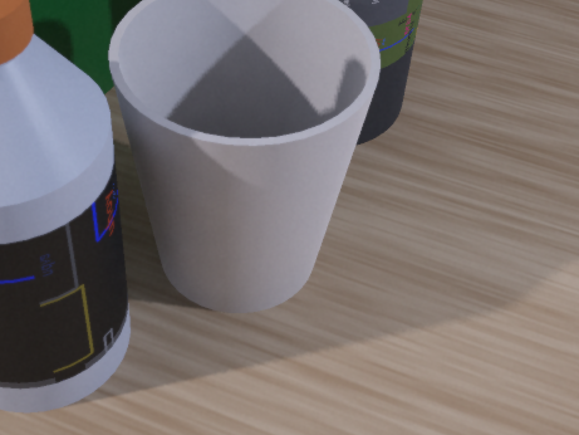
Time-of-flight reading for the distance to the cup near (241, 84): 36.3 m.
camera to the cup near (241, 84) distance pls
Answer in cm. I think there's been a mix-up: it looks like 36.3 cm, not 36.3 m.
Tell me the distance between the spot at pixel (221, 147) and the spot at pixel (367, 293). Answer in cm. ~11.2 cm
